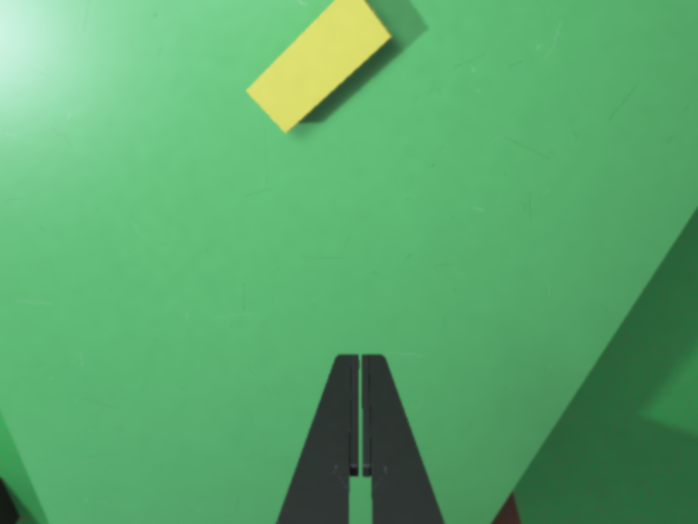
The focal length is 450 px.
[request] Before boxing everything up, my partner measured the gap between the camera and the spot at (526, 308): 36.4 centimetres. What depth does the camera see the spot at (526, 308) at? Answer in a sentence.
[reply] Relative to the camera, the spot at (526, 308) sits at a depth of 36.4 centimetres.
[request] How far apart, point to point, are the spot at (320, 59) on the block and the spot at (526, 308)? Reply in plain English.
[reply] Straight-line distance, the spot at (320, 59) on the block to the spot at (526, 308): 24.5 centimetres.
